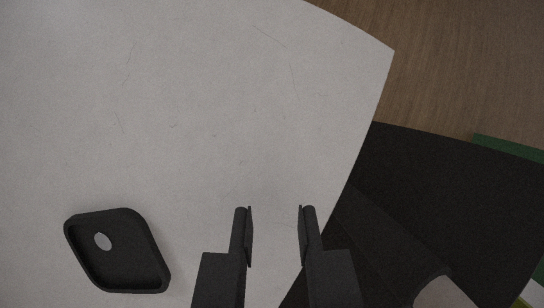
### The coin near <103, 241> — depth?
172 mm

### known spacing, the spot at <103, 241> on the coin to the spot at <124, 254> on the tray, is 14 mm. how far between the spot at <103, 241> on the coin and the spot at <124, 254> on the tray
14 mm

